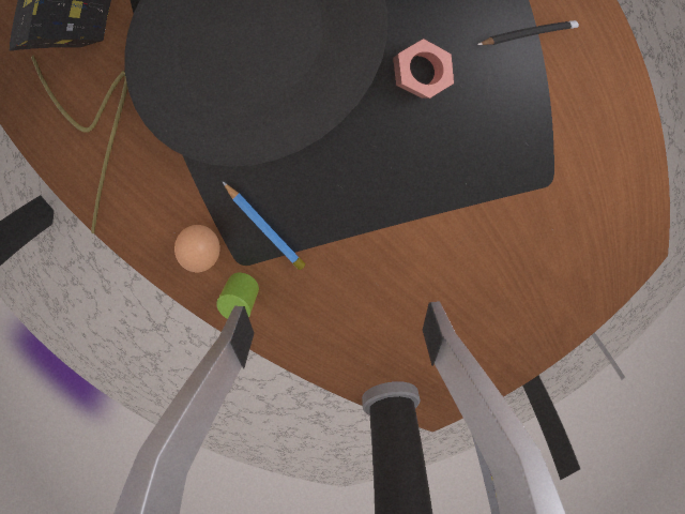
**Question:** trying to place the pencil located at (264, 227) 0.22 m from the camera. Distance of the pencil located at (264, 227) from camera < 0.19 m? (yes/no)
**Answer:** No

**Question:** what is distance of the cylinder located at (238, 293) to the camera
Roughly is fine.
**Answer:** 0.24 m

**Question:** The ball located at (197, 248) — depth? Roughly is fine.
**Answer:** 0.21 m

